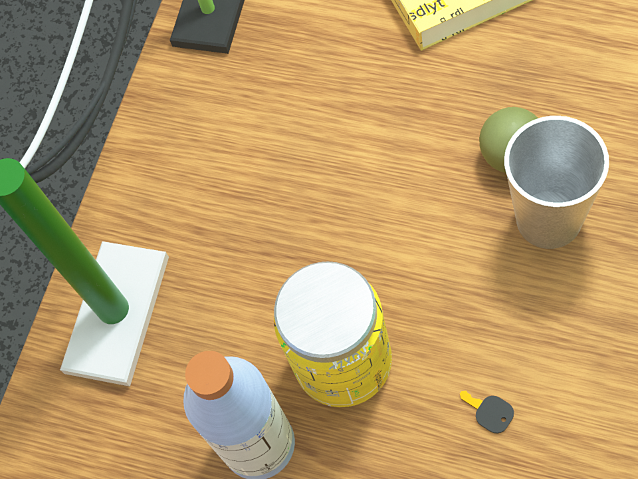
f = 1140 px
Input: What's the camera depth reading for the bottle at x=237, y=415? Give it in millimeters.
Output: 778 mm
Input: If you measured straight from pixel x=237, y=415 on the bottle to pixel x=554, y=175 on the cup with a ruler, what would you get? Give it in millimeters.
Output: 353 mm
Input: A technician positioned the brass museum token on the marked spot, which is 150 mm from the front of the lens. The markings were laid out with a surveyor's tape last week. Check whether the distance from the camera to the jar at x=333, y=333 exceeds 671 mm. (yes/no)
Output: yes
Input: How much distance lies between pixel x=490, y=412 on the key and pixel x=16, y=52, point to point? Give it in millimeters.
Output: 1624 mm
